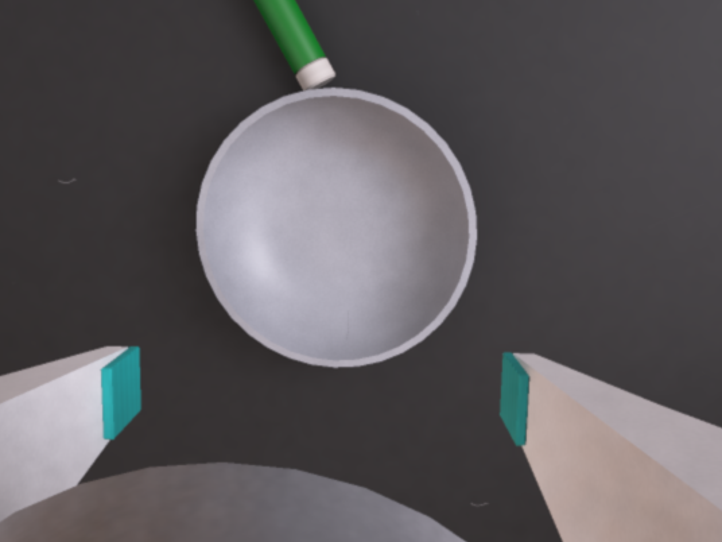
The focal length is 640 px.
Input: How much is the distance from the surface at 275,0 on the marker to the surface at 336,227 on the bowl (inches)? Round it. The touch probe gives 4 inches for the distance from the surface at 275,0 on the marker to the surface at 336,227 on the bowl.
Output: 4
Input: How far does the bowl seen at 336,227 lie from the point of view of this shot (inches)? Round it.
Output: 12
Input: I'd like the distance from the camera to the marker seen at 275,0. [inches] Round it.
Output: 10
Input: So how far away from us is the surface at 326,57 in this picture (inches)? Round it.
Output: 11
